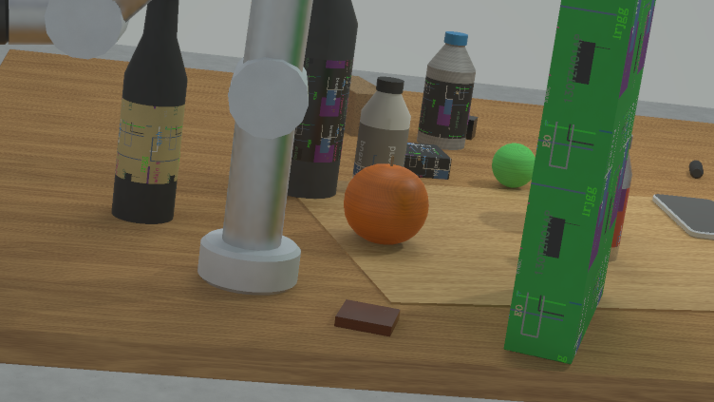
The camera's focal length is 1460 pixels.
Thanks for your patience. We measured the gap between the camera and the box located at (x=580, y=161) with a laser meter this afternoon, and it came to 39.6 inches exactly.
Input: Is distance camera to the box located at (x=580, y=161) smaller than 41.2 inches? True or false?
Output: True.
